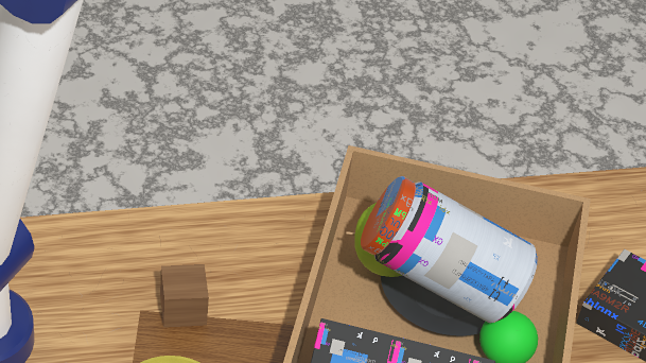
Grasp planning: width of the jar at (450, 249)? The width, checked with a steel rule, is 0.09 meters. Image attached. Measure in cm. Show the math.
Actual size ≈ 9.0 cm (from the question)
So the width is 9.0 cm.
